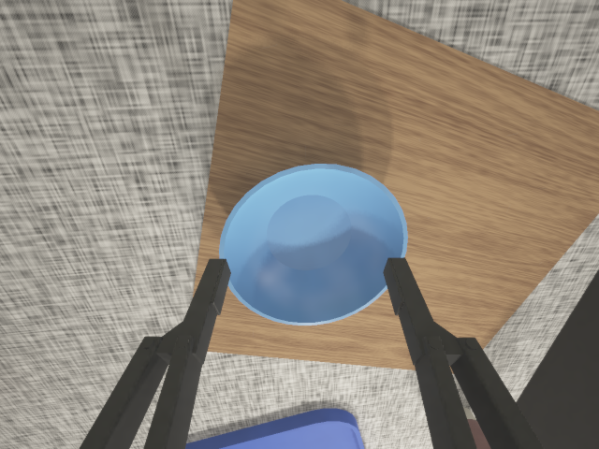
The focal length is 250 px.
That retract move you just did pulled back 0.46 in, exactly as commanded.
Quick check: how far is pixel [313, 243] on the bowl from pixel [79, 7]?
7.7 in
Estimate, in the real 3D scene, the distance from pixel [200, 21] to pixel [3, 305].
10.6 in
